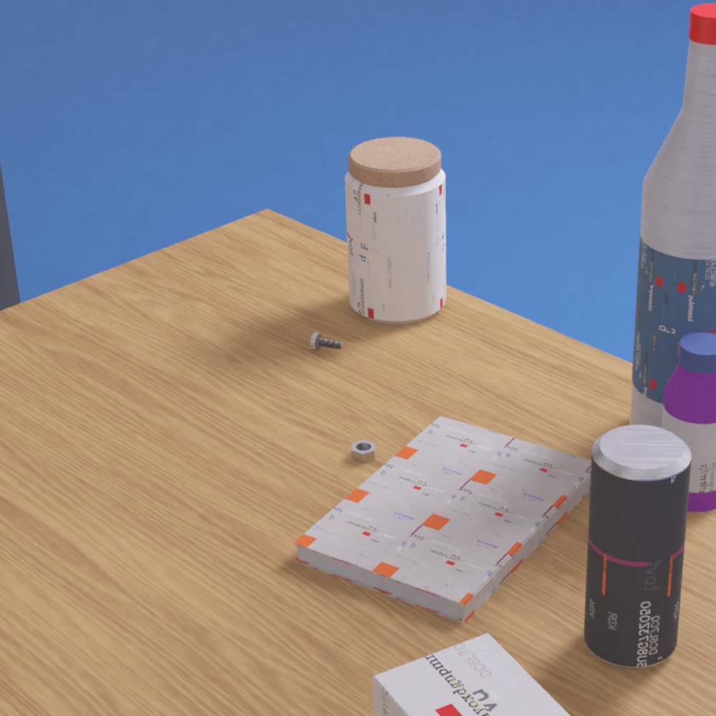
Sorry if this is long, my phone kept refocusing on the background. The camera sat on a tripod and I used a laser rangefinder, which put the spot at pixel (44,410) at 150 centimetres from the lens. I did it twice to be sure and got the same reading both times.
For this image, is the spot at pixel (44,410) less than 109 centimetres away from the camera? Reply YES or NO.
NO.
